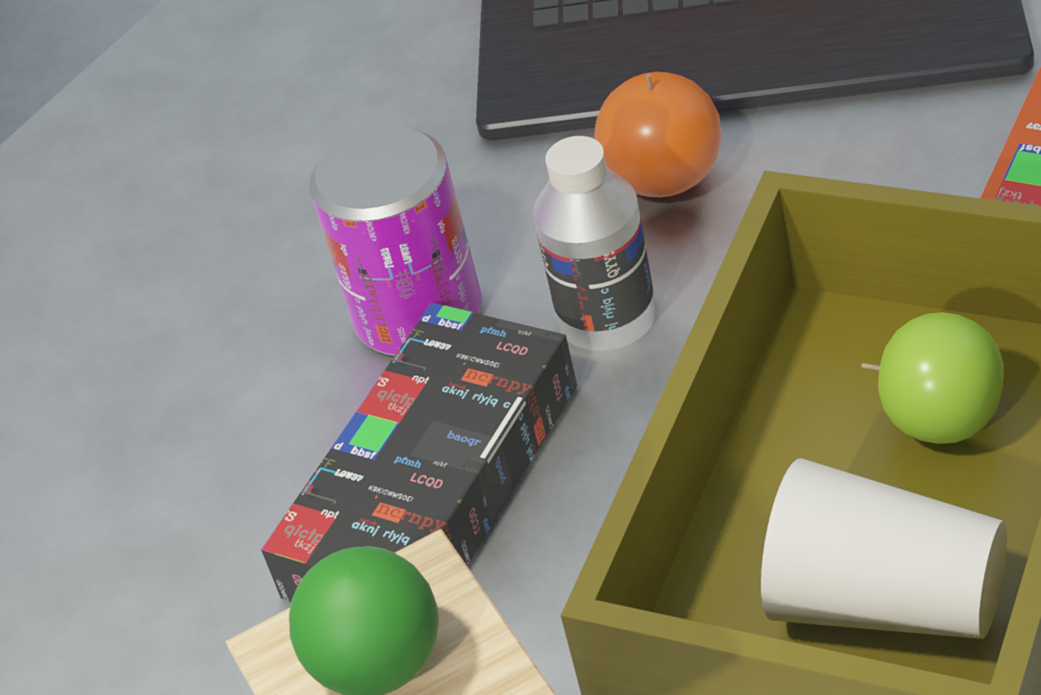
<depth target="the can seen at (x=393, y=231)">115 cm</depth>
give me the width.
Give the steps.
Depth = 115.0 cm (from the question)
Opposite edges: (332, 257), (460, 216)
Size in the image = √((460 - 332)² + (257 - 216)²) = 134 px
Focal length ≈ 2160 px
Physical size = depth · size in the image / focal length = 115.0 · 134 / 2160 = 7.1 cm
